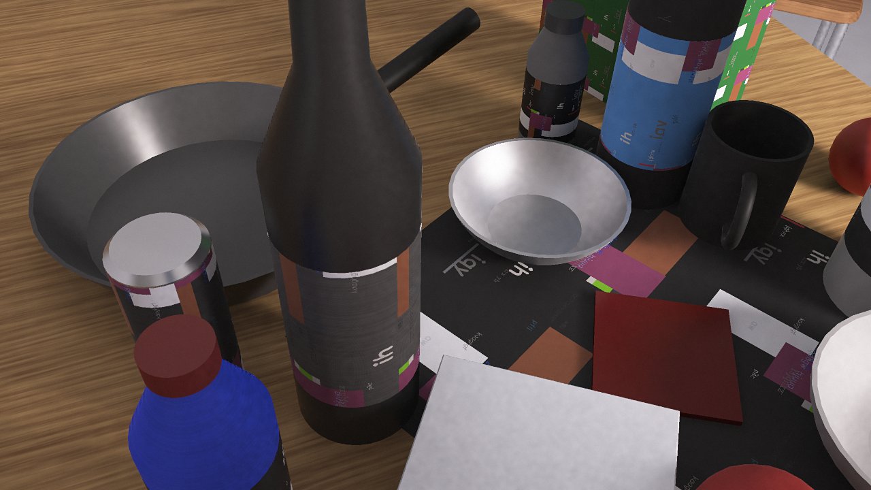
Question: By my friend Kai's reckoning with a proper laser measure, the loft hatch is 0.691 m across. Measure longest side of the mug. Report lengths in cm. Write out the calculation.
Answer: Depth ≈ 57.6 cm
Edge pixels: (714, 245), (771, 104)
Size in pixels = sqrt((771 - 714)^2 + (245 - 104)^2) = 152 px
Focal length ≈ 770 px
Actual size = depth * size in pixels / focal length = 57.6 * 152 / 770 = 11.4 cm
